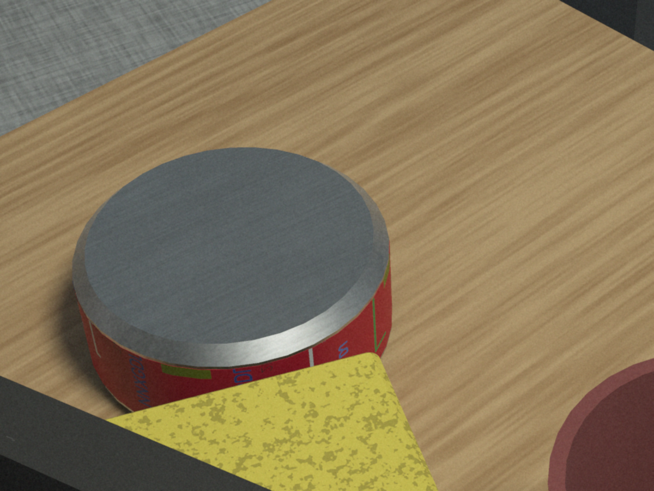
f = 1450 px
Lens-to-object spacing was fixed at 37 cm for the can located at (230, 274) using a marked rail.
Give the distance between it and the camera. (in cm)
The depth is 37 cm.
